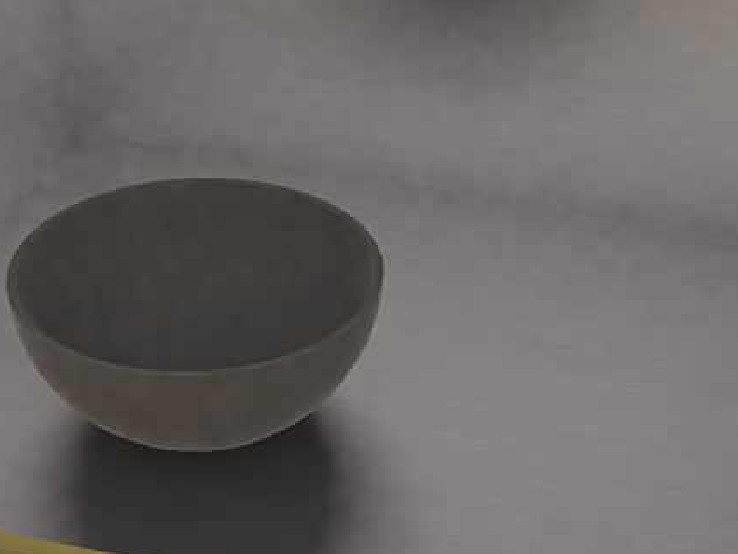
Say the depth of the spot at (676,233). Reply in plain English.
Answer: 1.384 metres from the camera.
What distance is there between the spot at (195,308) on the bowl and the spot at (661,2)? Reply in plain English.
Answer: It's about 0.223 metres.
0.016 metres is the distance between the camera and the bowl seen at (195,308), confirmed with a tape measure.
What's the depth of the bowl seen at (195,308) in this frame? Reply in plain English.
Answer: Roughly 1.314 metres. The 0.016 metres figure must have the wrong number or unit.
